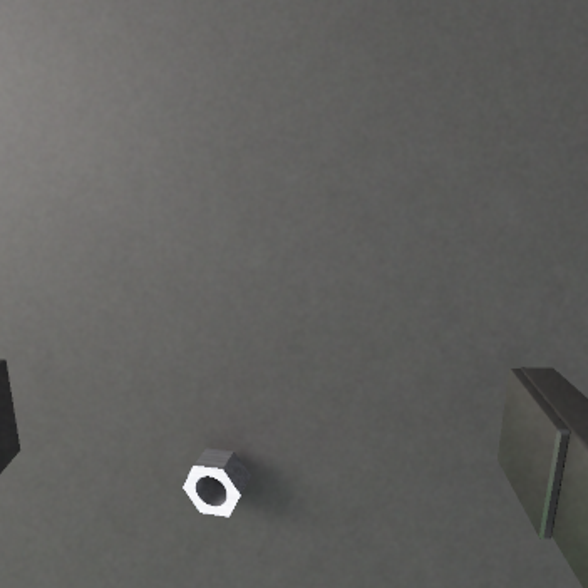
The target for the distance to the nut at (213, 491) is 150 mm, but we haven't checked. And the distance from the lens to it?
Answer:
around 190 mm
